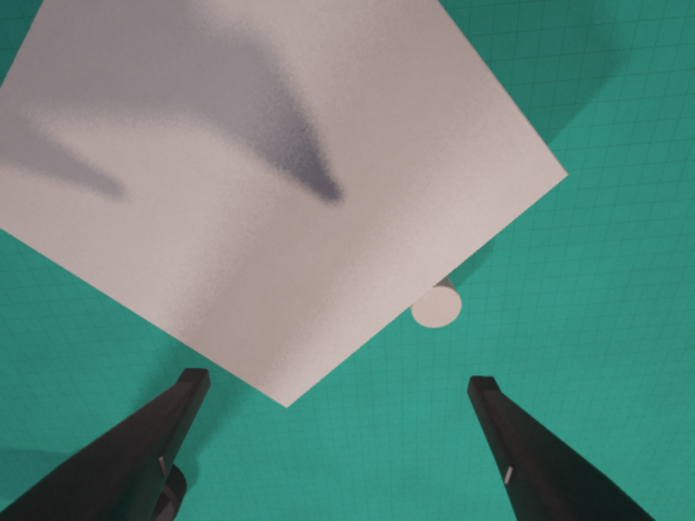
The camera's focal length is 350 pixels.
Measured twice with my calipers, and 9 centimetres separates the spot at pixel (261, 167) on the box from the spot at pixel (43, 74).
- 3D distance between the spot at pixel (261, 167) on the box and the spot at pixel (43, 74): 9 centimetres.
